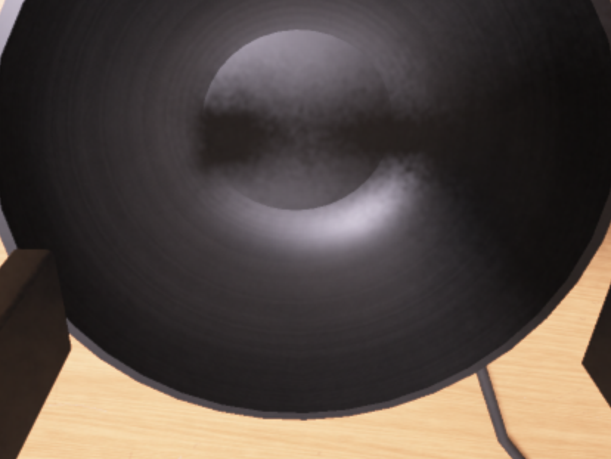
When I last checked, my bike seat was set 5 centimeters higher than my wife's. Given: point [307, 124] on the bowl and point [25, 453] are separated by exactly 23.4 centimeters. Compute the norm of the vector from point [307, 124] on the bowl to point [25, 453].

I get 23.4 centimeters.

